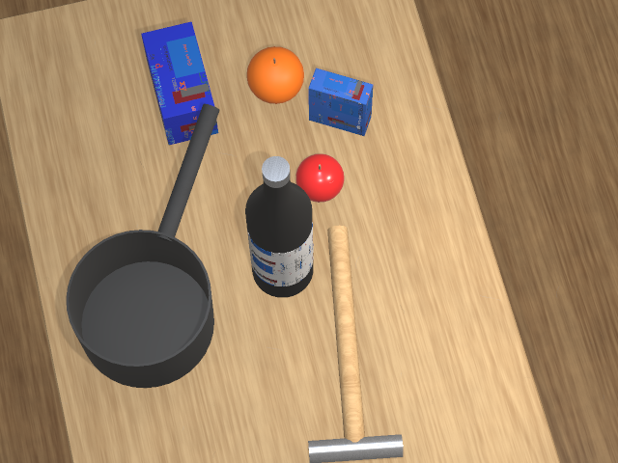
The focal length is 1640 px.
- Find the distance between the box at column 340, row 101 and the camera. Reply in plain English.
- Maybe 6.6 feet.
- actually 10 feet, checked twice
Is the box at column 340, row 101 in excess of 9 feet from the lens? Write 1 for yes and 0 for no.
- 1
